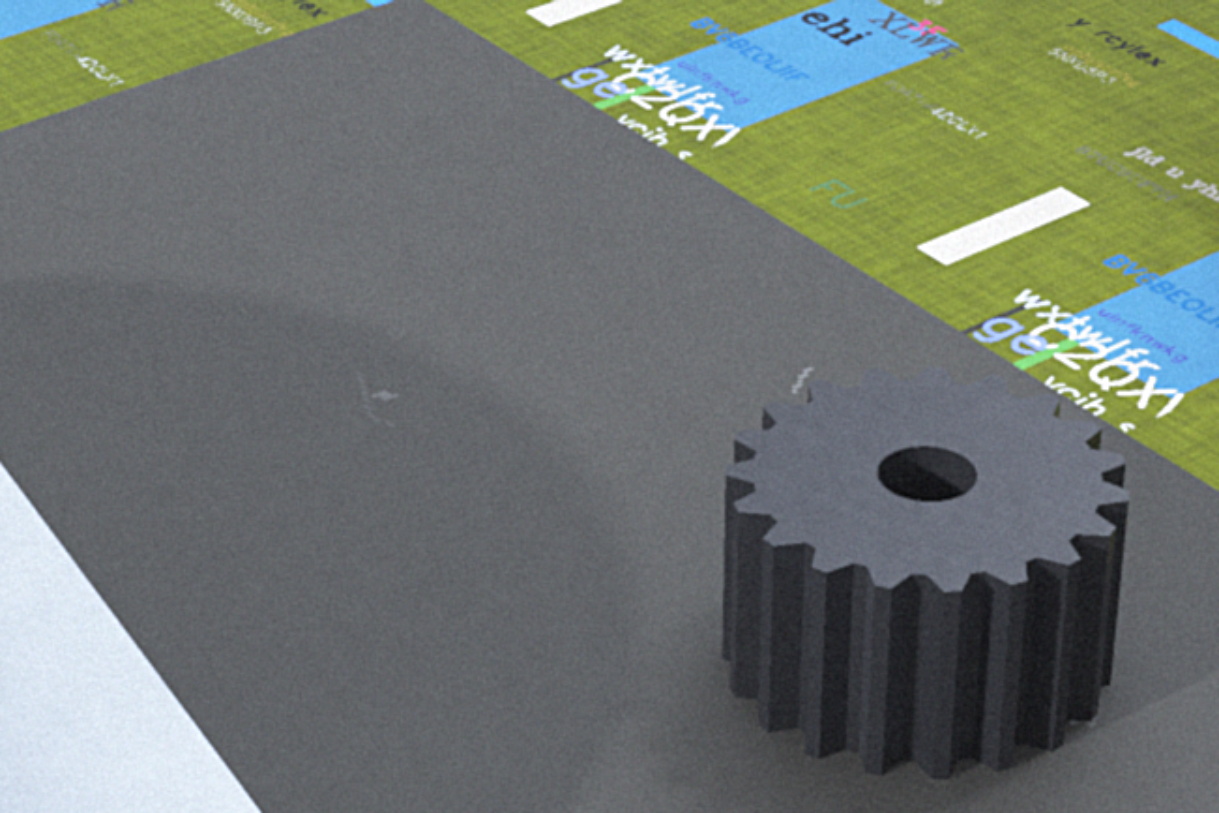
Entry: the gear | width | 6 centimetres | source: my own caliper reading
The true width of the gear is 6 centimetres.
